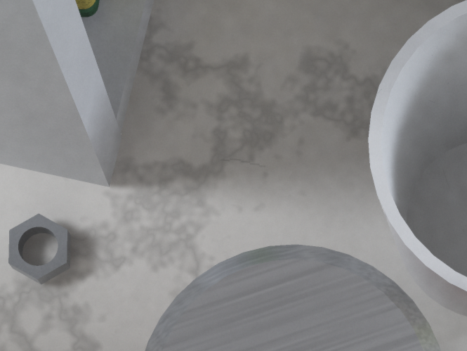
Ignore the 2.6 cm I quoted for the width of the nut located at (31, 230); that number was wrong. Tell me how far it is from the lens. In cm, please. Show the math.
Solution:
True span ≈ 1.8 cm
Edge pixels: (10, 265), (68, 232)
Apparent span = √((68 - 10)² + (265 - 232)²) = 67 px
Focal length ≈ 1830 px
Depth = focal length × true span / apparent span = 1830 × 1.8 / 67 = 49.2 cm
